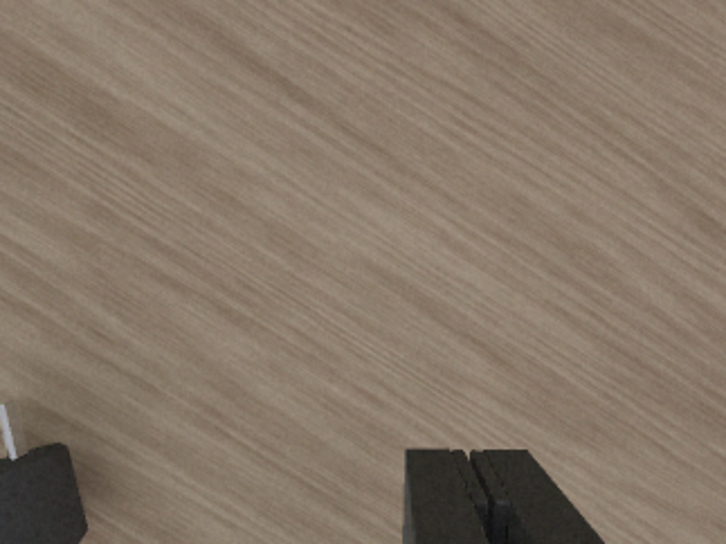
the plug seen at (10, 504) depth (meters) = 0.12
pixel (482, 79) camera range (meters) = 0.19
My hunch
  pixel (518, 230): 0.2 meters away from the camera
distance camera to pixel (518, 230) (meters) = 0.19
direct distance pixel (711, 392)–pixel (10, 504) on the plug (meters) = 0.23
